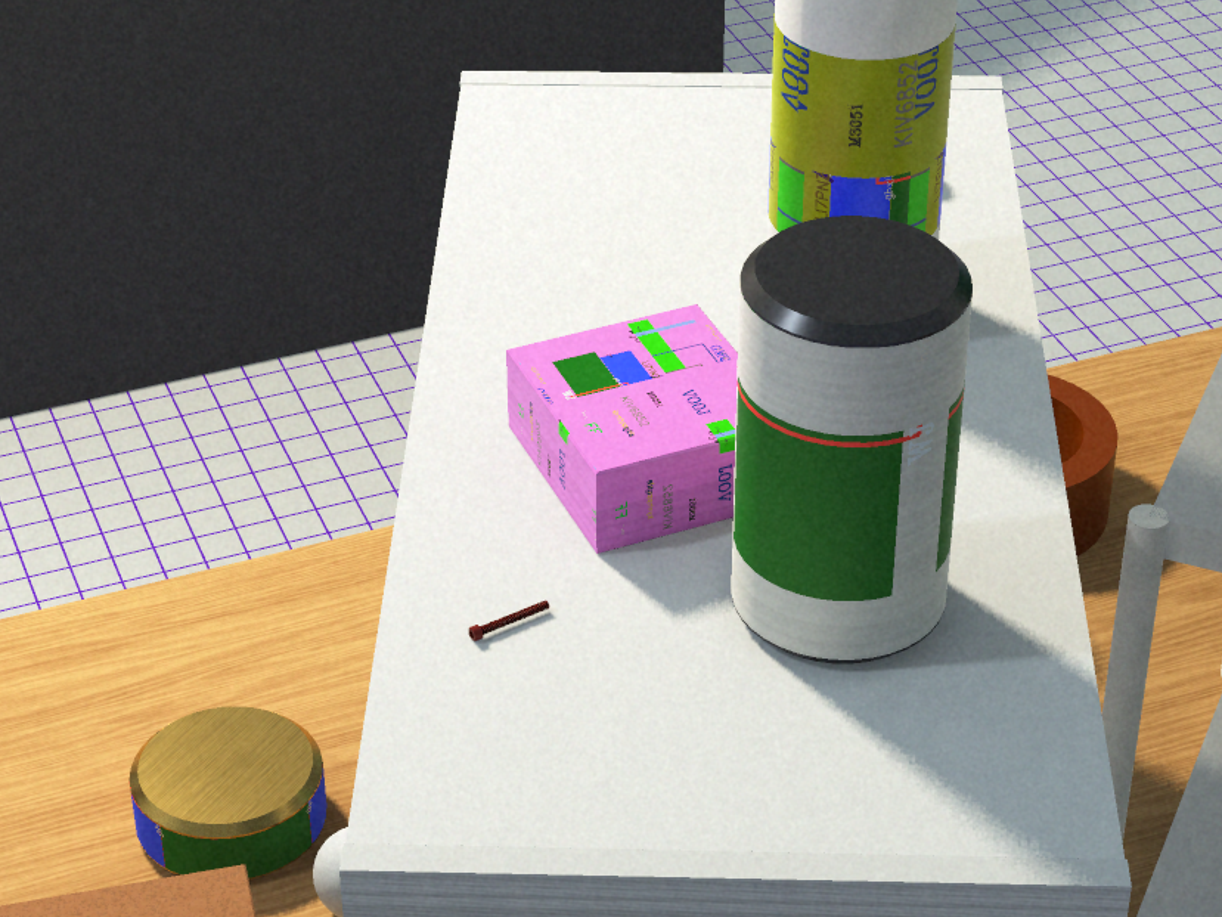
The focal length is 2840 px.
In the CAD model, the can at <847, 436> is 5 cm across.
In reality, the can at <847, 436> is 5 cm wide.
